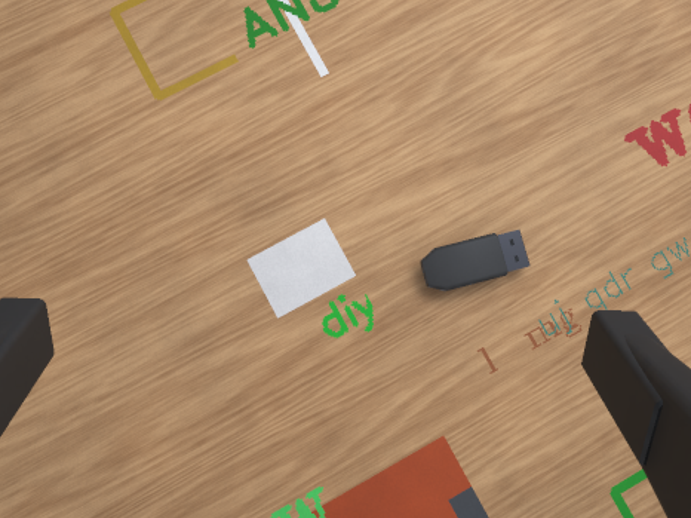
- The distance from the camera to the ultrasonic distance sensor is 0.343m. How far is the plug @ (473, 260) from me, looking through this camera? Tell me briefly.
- About 0.244m from the camera.
